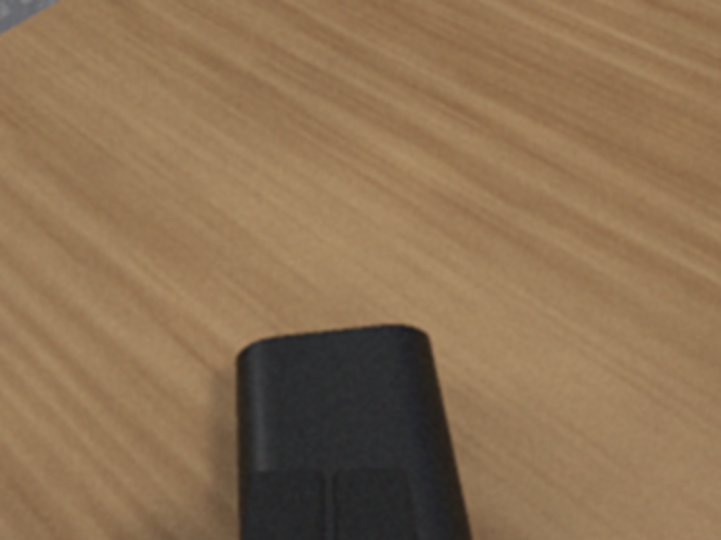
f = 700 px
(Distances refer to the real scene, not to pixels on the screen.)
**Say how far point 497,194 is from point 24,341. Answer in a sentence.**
A string stretched from point 497,194 to point 24,341 would measure 12 centimetres.

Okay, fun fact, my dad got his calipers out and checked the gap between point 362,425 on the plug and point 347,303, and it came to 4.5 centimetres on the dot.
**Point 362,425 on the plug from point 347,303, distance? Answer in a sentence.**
As the crow flies, point 362,425 on the plug to point 347,303 is 4.5 centimetres.

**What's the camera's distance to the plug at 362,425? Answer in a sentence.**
Along the camera's viewing axis, the plug at 362,425 is 12.1 centimetres out.

